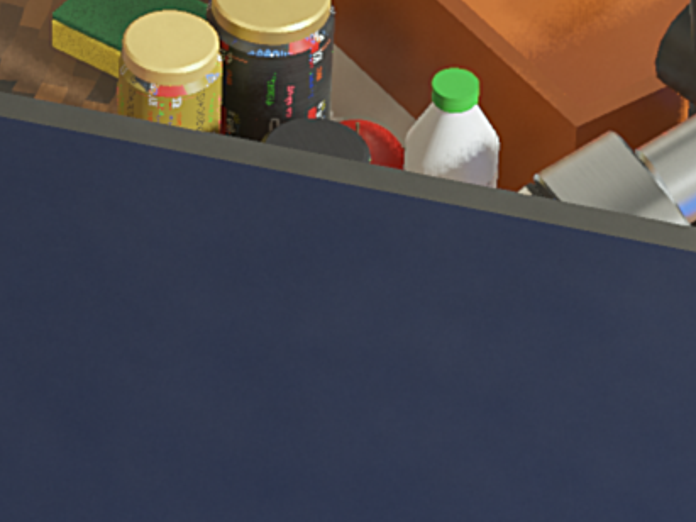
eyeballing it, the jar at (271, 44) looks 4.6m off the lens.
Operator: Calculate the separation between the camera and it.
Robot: 4.5m
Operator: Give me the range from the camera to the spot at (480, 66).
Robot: 4.51m
